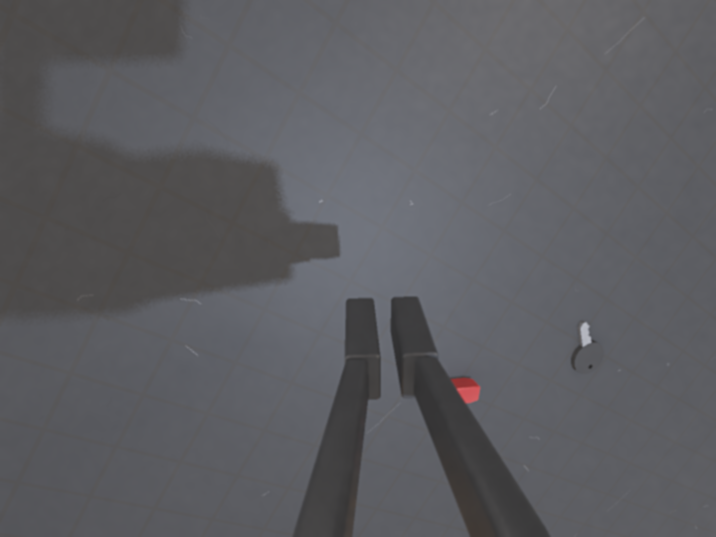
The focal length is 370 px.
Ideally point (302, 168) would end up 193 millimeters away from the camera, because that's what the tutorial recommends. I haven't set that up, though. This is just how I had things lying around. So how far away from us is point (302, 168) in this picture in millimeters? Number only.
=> 196
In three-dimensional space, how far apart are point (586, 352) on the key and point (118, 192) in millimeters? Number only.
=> 326
